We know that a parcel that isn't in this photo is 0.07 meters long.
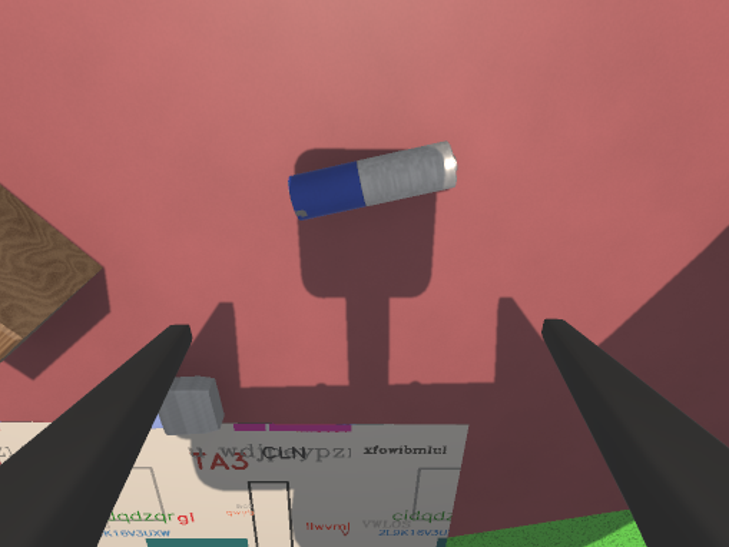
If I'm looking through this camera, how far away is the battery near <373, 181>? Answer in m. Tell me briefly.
0.13 meters.
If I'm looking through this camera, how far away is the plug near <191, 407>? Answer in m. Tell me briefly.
0.18 meters.
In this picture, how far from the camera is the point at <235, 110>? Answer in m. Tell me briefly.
Roughly 0.13 meters from the viewpoint.
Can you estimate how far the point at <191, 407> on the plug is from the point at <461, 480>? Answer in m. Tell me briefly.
Around 0.13 meters, point to point.
